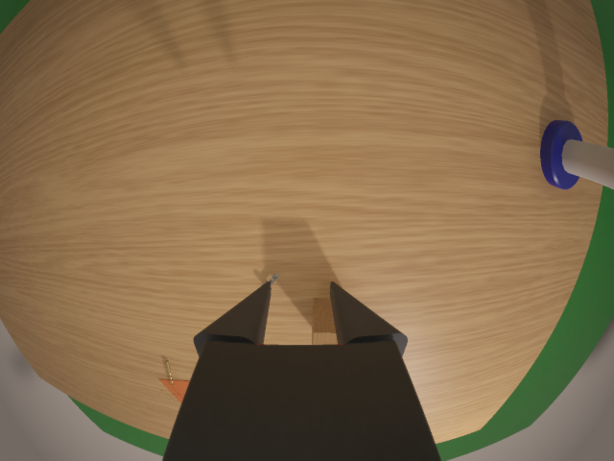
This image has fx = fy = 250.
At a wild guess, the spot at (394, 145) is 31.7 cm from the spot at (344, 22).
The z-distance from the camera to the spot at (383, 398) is 7.1 cm.
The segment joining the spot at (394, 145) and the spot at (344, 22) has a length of 12.8 cm.
